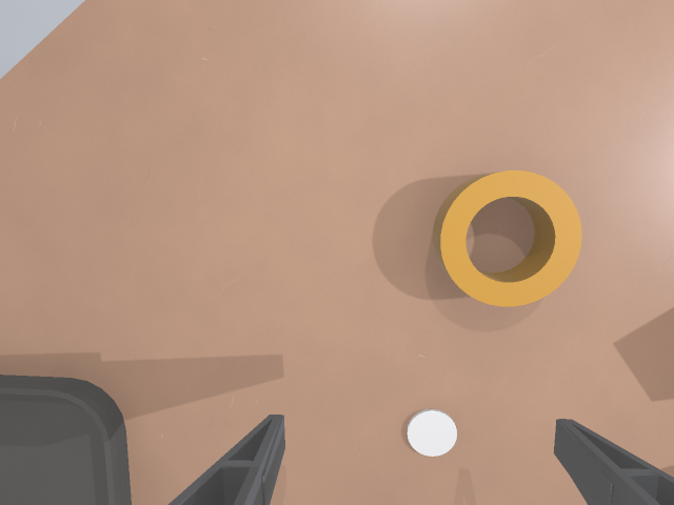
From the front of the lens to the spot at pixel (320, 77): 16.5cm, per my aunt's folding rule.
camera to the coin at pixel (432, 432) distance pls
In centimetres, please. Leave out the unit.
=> 18.2
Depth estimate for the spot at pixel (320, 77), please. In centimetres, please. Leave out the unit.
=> 16.5
